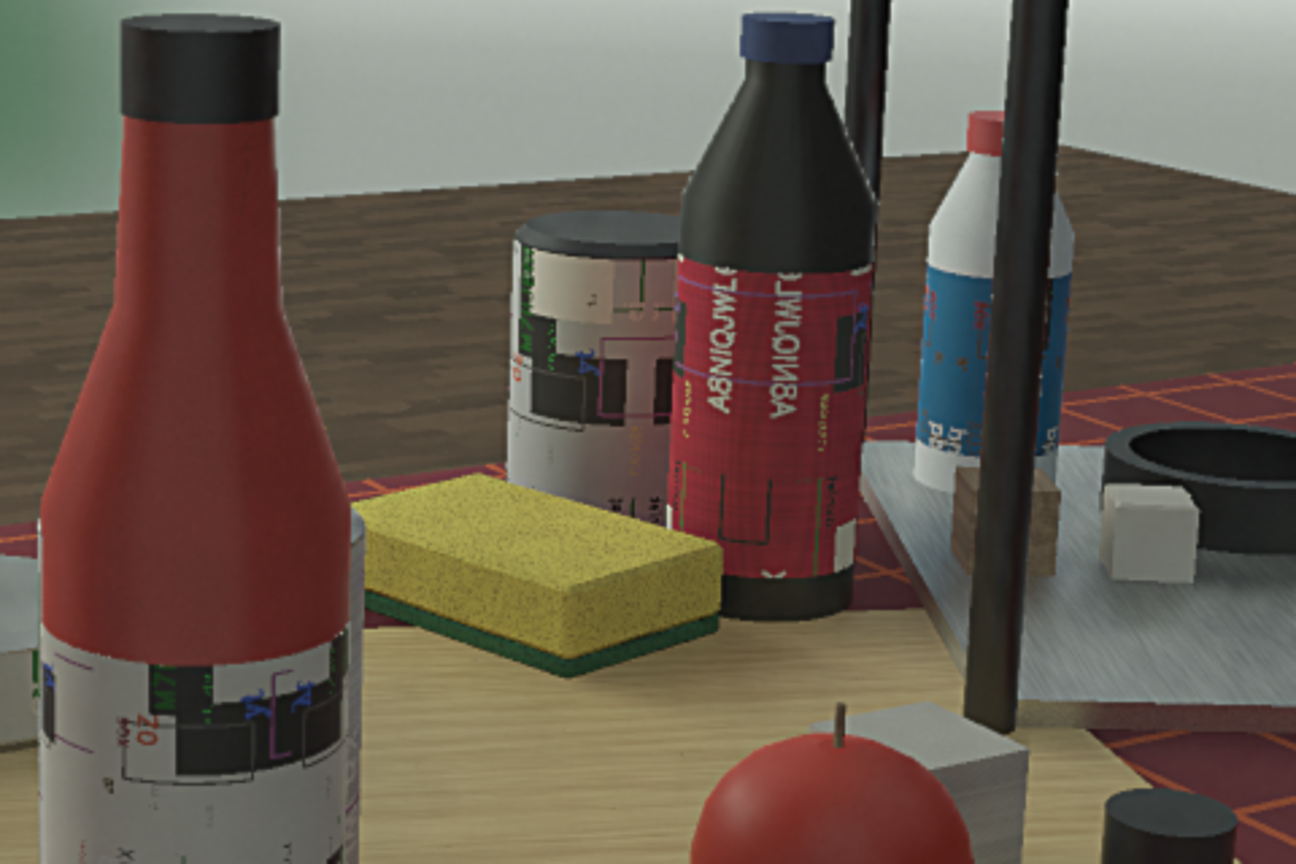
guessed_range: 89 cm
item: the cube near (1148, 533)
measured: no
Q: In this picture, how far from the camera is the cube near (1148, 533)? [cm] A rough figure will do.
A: ~95 cm
